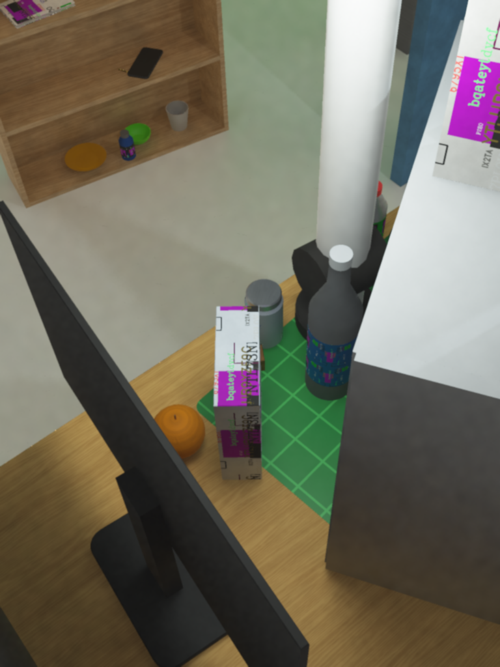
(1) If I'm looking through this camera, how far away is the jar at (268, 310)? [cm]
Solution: 124.5 cm
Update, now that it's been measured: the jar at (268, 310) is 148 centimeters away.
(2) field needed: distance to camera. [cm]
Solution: 148 cm
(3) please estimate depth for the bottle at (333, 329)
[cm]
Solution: 133 cm
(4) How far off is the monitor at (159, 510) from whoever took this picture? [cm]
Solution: 105.1 cm
